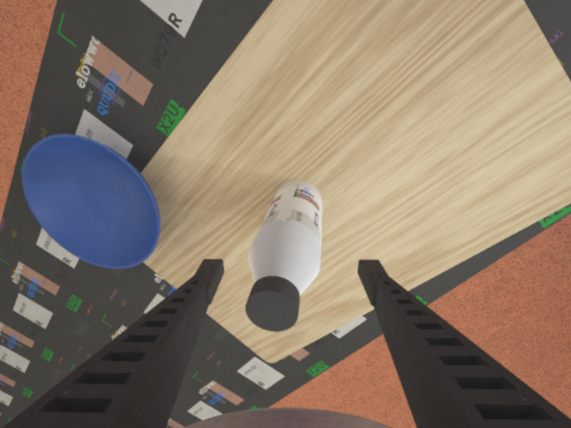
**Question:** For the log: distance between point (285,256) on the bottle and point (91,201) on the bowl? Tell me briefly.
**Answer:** Somewhere around 29 cm.

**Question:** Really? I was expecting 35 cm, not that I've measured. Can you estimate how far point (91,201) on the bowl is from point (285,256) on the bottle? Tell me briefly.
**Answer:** My estimate is 29 cm.

